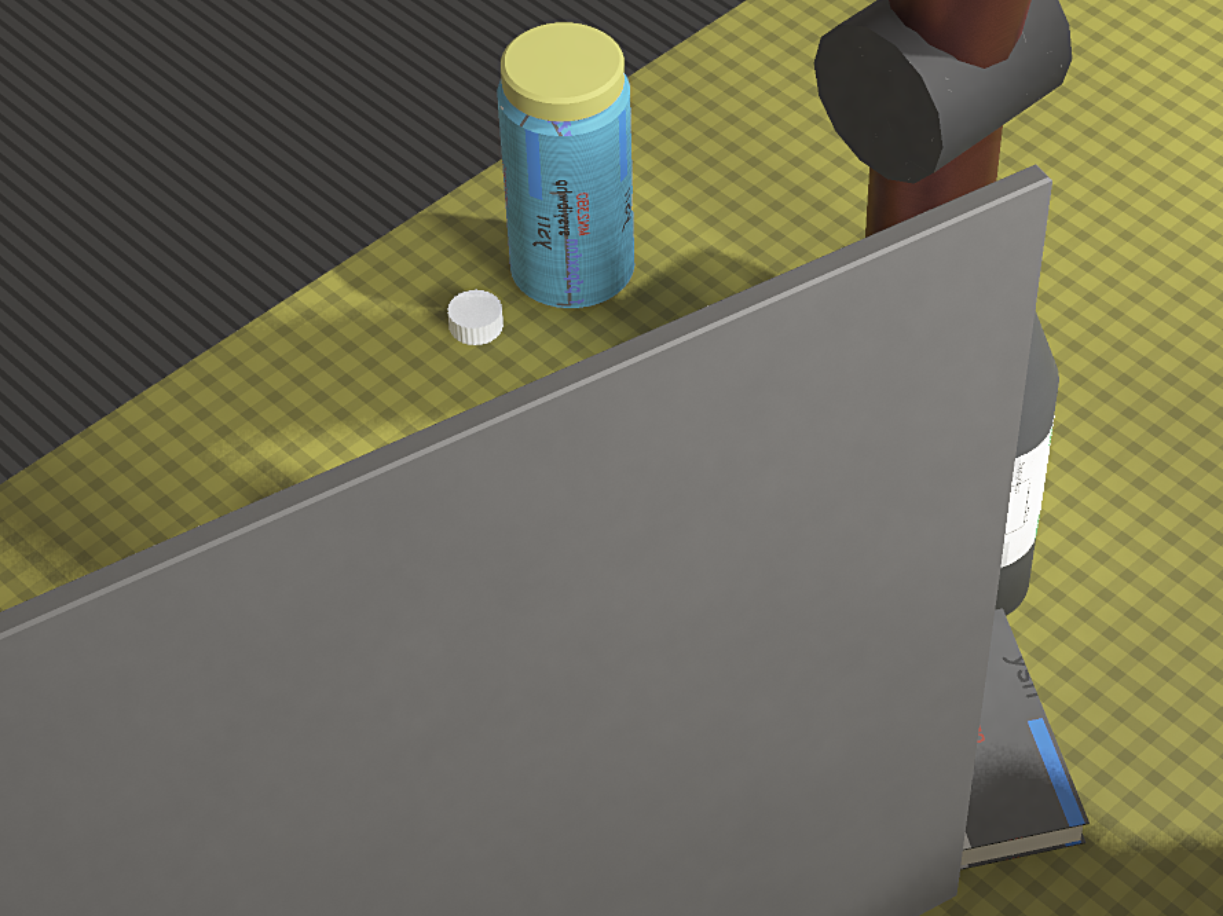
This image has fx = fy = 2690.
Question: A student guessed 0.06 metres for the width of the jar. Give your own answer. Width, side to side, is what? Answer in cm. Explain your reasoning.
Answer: Depth ≈ 132.0 cm
Edges: (503, 167), (631, 162)
Apparent span = √((631 - 503)² + (167 - 162)²) = 128 px
Real span = depth × apparent span / focal length = 132.0 × 128 / 2690 = 6.3 cm
